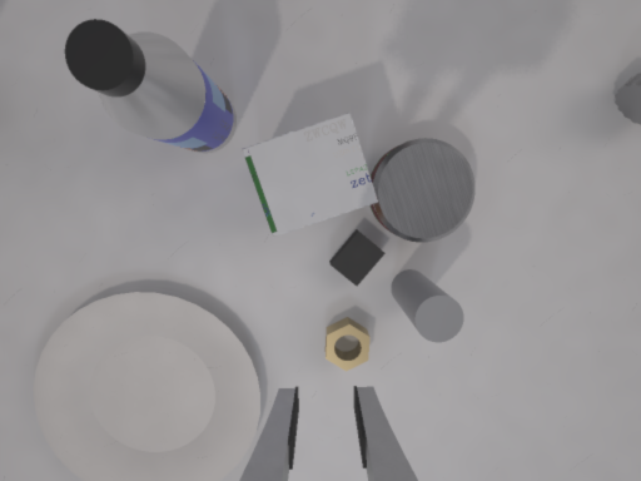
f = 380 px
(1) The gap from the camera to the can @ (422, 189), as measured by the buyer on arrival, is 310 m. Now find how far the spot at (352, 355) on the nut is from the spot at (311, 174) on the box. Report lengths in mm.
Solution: 185 mm
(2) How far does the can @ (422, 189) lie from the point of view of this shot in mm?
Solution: About 311 mm, going by the photo. Is 310 m a typo?
